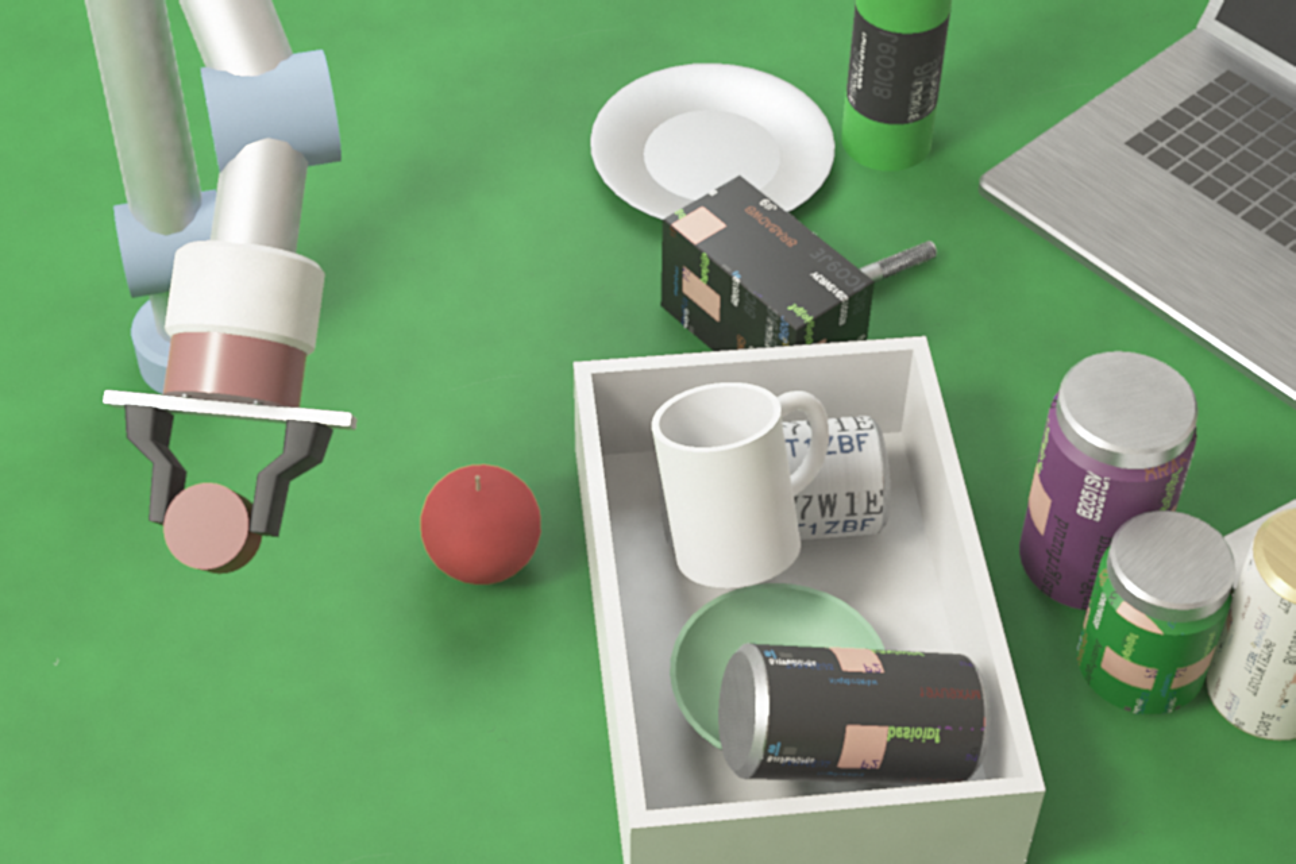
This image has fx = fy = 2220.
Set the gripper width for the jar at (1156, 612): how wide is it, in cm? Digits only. 6.6
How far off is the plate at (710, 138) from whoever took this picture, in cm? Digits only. 147.3
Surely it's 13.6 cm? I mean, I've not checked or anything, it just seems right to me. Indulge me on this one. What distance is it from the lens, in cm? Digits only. 147.3
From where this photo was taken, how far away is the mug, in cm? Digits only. 111.8
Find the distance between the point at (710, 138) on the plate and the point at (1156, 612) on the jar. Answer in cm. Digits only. 50.5
